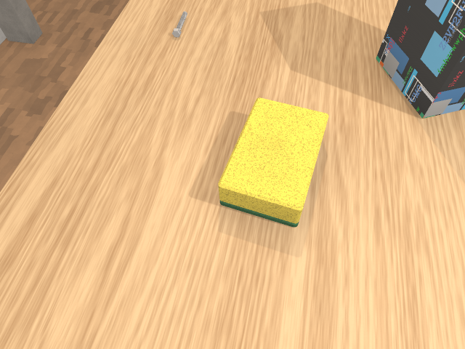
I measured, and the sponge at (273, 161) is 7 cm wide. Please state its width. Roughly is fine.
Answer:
7 cm
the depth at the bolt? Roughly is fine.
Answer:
Around 46 cm
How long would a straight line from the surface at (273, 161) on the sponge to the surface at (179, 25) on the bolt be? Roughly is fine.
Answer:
Around 26 cm
